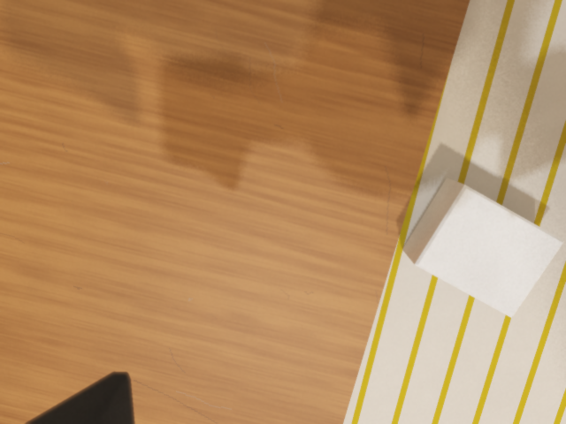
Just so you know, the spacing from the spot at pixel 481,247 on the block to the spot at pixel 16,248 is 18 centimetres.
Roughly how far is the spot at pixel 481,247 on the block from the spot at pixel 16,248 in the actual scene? It comes to 18 centimetres.
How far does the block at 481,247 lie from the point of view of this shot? It's 17.5 centimetres away.
